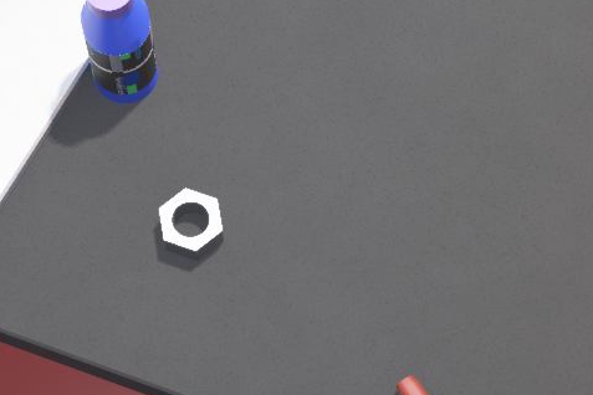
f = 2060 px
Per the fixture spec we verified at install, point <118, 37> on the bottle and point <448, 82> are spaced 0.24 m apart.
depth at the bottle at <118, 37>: 1.33 m
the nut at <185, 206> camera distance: 1.38 m
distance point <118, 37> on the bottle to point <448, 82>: 0.24 m
